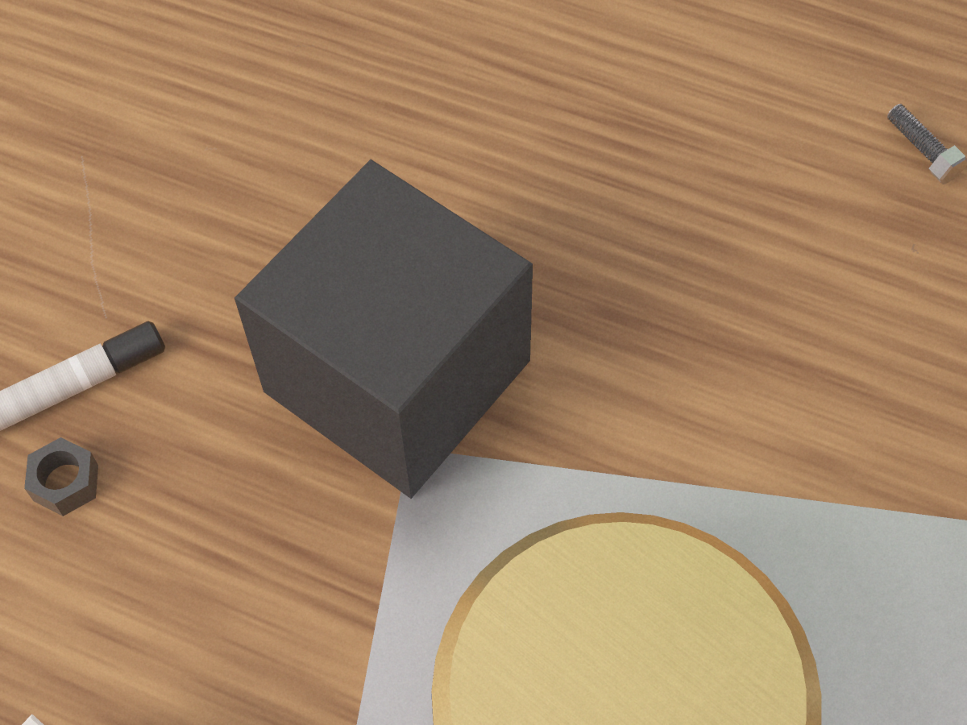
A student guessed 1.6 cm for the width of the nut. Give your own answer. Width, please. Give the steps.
Distance from the camera ~ 38.5 cm
Edges: (29, 494), (93, 458)
Size in pixels = sqrt((93 - 29)**2 + (494 - 458)**2) = 73 px
Focal length ~ 1520 px
Physical size = distance from the camera * size in pixels / focal length = 38.5 * 73 / 1520 = 1.8 cm
